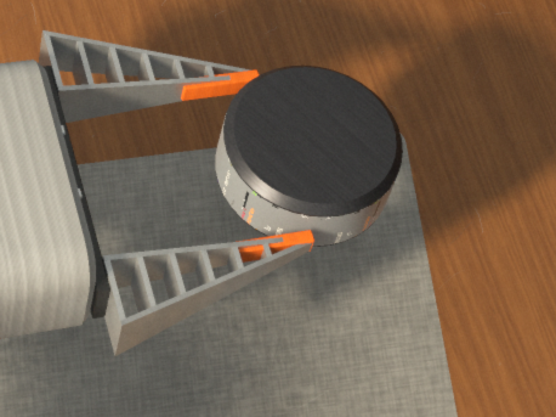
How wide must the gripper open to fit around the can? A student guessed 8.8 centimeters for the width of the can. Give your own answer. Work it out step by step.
Depth ≈ 88.0 cm
Opposite edges: (222, 133), (396, 177)
Apparent size = √((396 − 222)² + (177 − 133)²) = 179 px
Focal length ≈ 1910 px
Physical size = depth × apparent size ÷ focal length = 88.0 × 179 ÷ 1910 = 8.2 cm
